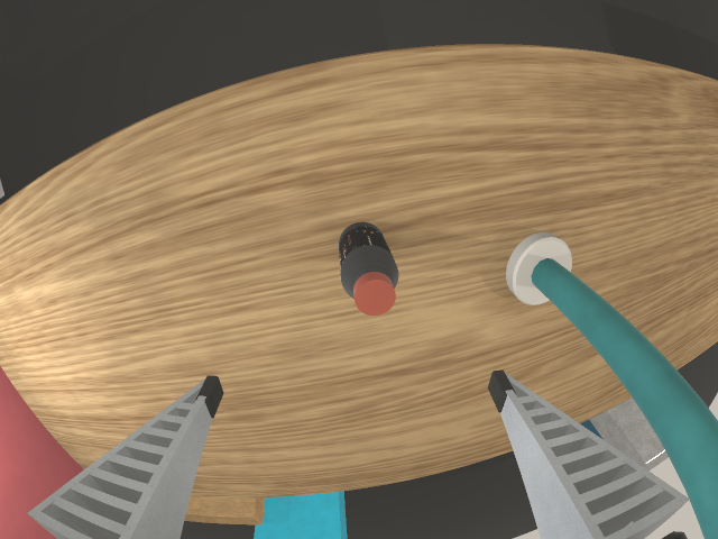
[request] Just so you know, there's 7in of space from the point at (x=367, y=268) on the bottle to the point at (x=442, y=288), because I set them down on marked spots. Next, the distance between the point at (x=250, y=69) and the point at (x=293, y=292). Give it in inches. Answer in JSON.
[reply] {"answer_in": 41}
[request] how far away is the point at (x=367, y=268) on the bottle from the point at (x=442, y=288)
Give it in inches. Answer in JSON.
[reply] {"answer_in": 7}
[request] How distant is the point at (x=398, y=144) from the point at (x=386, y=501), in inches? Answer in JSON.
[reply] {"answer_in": 112}
